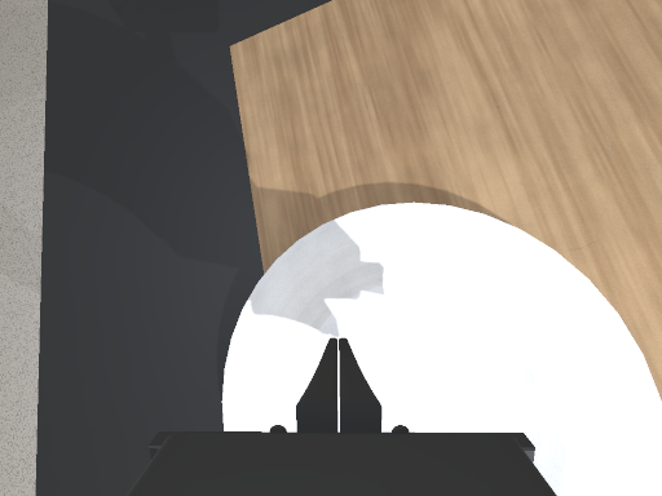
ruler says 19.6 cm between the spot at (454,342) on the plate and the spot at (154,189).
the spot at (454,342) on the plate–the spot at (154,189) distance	19.6 cm
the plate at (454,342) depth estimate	12.3 cm
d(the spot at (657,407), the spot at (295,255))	13.9 cm
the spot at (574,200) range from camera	12.5 cm
